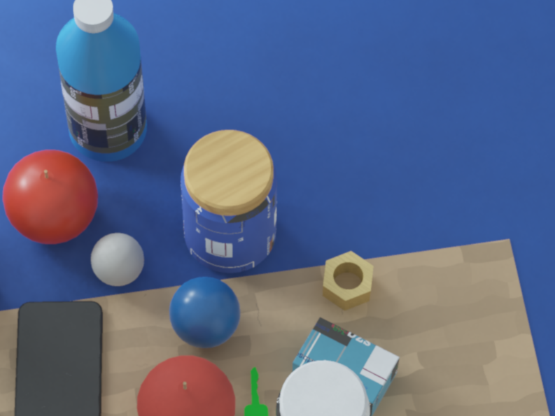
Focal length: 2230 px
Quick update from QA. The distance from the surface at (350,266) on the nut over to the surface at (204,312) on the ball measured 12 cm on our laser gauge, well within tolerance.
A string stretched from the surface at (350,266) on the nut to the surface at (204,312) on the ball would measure 12 cm.
